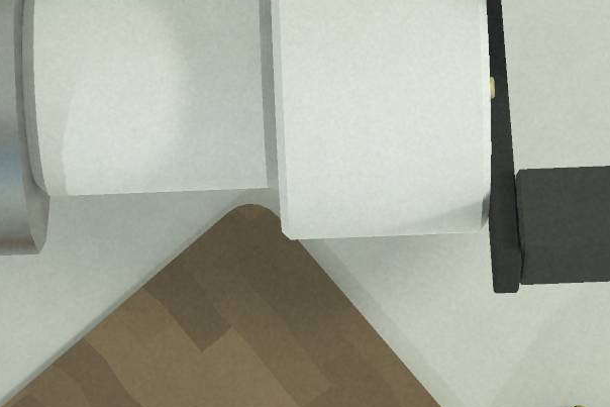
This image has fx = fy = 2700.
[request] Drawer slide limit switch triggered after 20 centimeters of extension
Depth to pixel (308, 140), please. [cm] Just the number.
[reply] 61.7
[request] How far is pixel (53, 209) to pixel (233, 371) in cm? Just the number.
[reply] 7.3
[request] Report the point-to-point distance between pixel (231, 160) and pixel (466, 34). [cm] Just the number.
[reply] 6.4
